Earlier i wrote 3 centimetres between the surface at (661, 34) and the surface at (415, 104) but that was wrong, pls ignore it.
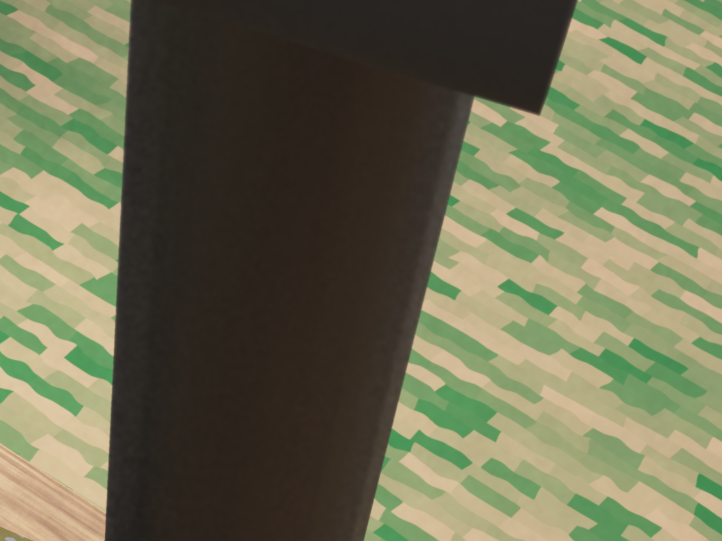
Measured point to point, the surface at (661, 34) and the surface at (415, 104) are 229.4 centimetres apart.
